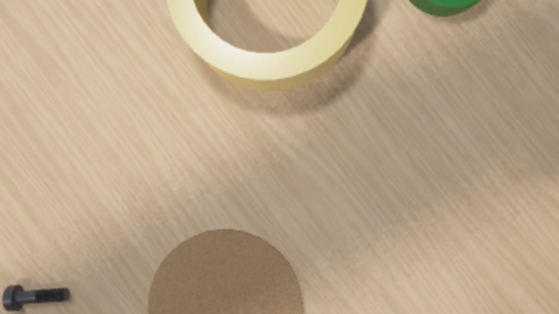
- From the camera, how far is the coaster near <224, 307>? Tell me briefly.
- 30.8 centimeters or so.
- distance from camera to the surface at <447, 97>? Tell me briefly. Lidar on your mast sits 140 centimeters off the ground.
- Approximately 30.7 centimeters.
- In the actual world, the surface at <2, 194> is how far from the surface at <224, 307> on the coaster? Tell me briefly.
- approx 15 centimeters
